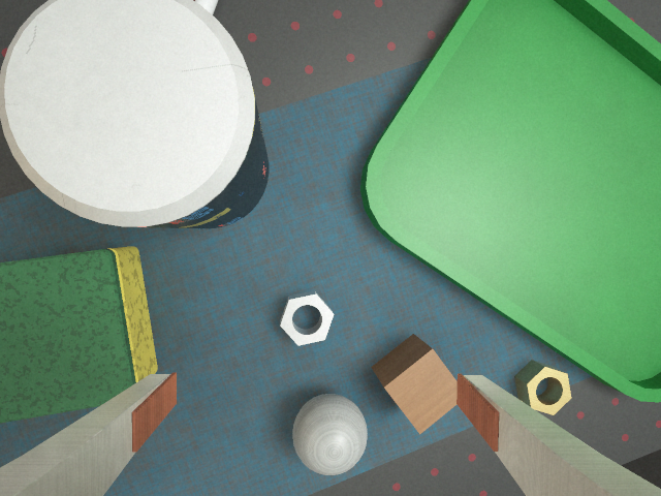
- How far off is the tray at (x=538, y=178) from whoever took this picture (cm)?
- 24.8 centimetres
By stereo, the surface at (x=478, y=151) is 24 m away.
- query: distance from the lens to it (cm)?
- About 24.3 centimetres, going by the photo. Is 24 m a typo?
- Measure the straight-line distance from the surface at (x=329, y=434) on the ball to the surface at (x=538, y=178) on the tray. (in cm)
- 18.7 centimetres
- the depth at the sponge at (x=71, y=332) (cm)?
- 18.8 centimetres
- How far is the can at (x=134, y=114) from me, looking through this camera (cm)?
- 10.9 centimetres
